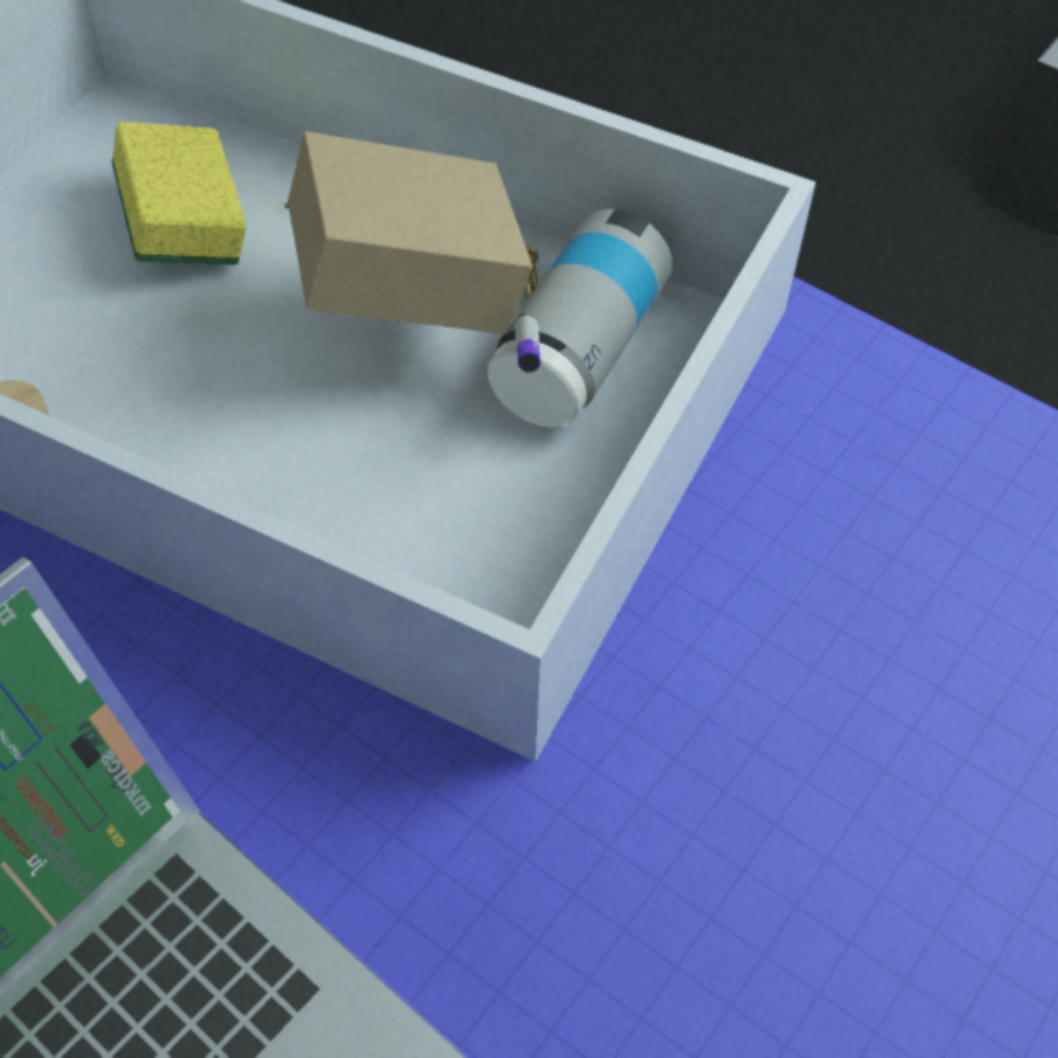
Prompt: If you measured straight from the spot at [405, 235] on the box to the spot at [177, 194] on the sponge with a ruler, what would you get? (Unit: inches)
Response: About 8.8 inches apart.

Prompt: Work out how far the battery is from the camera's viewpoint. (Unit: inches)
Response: Approximately 34.1 inches.

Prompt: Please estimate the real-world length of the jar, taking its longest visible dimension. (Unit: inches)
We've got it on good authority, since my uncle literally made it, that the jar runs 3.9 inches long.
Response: 3.9 inches.

